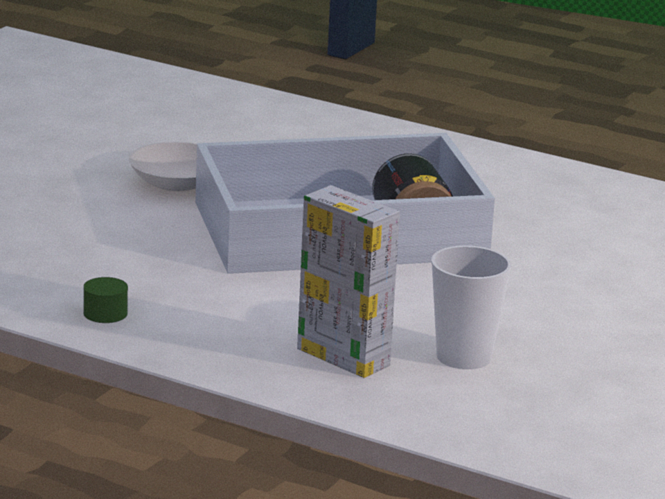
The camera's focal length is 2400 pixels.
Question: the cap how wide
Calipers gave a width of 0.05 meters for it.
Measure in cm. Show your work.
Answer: True size ≈ 5.0 cm (from the question)
There's nothing to calculate: the width is 5.0 cm.
